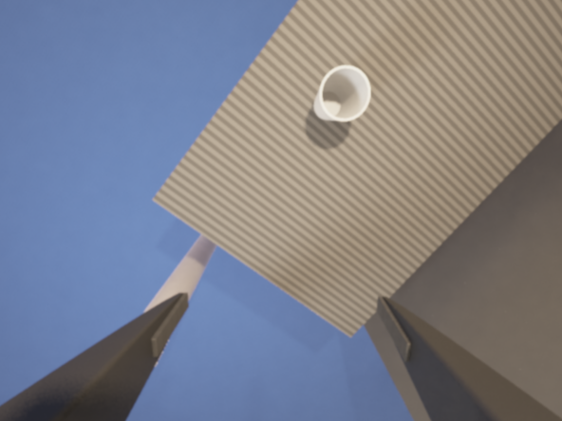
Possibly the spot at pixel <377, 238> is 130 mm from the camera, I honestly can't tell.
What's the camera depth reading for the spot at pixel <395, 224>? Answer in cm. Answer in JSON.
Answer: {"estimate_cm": 54}
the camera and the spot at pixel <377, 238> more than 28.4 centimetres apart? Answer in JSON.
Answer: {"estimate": true}
